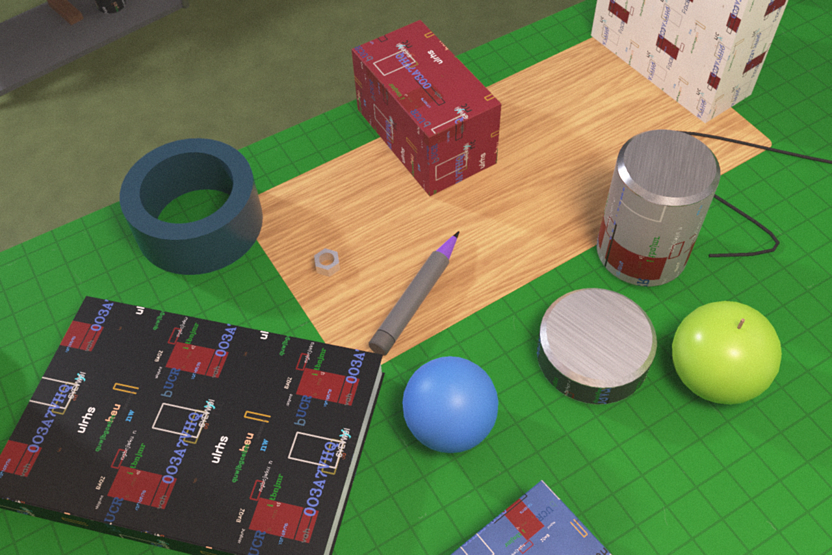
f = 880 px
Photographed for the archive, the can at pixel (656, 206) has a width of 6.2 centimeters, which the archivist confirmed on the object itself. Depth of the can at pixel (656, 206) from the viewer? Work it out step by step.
Actual size ≈ 6.2 cm, as given
Opposite edges: (609, 192), (702, 223)
Size in pixels = √((702 - 609)² + (223 - 192)²) = 98 px
Distance from the camera = focal length × actual size / size in pixels = 880 × 6.2 / 98 = 55.7 cm
